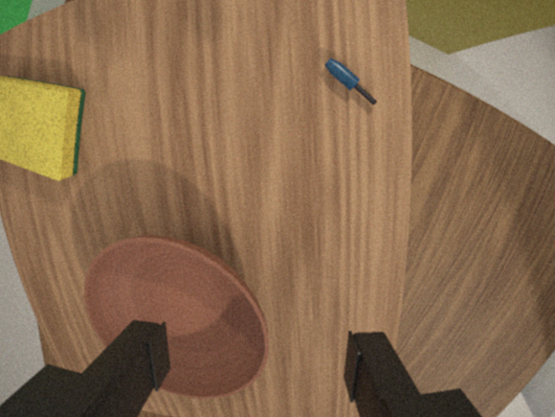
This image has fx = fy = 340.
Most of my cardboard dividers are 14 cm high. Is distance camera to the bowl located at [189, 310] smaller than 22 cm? no
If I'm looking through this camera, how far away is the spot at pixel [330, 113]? About 22 cm.
